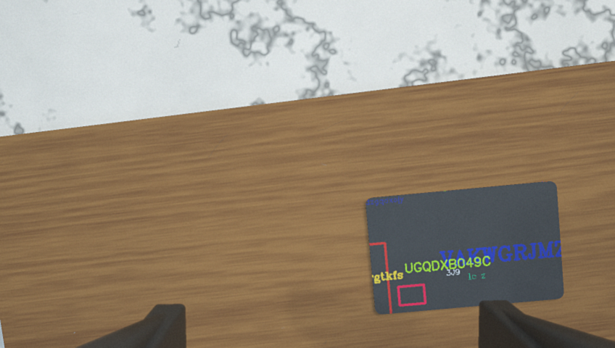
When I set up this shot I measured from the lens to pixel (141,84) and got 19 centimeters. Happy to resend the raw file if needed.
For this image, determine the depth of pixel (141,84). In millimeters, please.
It's 190 mm, as stated.
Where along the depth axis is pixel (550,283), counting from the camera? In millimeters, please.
189 mm from the camera.
